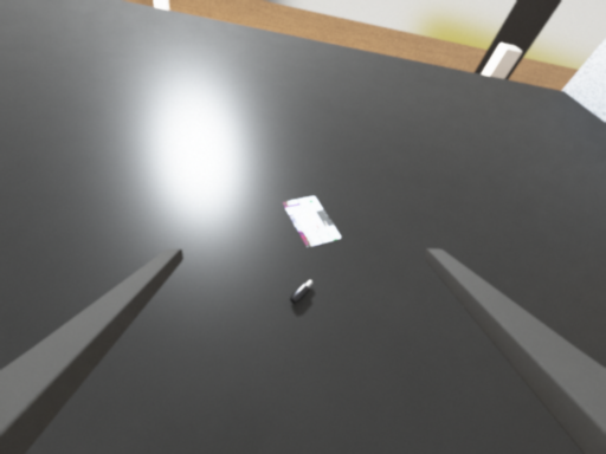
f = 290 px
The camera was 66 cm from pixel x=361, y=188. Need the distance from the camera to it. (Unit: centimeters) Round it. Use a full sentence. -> The range from the camera to pixel x=361, y=188 is 66 cm.
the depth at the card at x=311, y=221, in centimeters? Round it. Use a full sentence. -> The range from the camera to the card at x=311, y=221 is 56 cm.
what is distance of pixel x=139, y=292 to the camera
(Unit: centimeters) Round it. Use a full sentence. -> Measured from the camera, pixel x=139, y=292 is 12 cm away.
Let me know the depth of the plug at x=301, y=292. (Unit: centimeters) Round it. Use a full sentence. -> Relative to the camera, the plug at x=301, y=292 sits at a depth of 44 cm.
